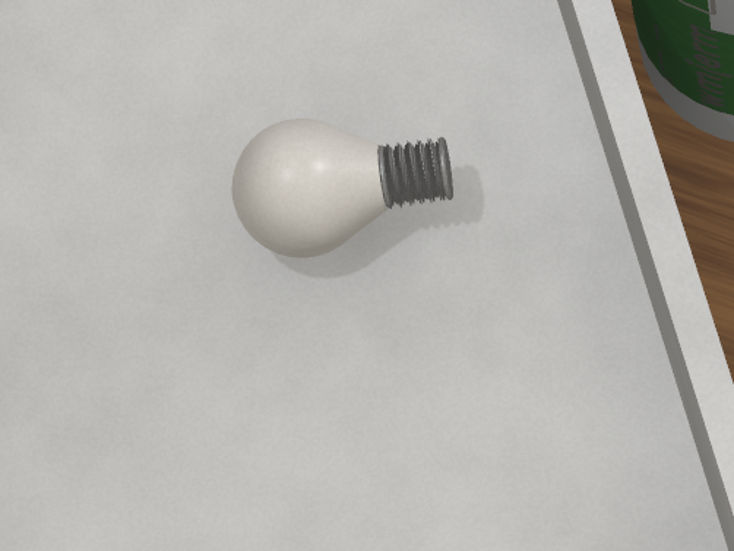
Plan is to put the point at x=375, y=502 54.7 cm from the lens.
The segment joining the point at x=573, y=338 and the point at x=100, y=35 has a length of 13 cm.
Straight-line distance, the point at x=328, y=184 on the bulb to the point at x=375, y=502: 6.7 cm.
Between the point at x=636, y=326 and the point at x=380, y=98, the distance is 7.8 cm.
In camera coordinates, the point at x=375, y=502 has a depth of 63.3 cm.
